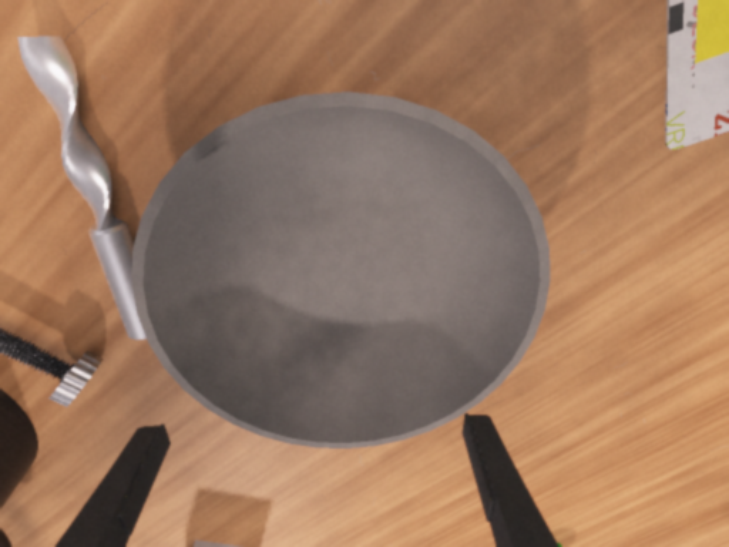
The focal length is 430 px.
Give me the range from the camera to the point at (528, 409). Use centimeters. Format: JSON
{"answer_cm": 19.1}

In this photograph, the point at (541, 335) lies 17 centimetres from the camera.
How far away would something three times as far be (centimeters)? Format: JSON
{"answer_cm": 51}

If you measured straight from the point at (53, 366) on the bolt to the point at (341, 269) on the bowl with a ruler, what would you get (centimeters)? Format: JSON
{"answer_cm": 10.6}

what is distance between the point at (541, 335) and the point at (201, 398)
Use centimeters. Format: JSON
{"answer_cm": 12.8}

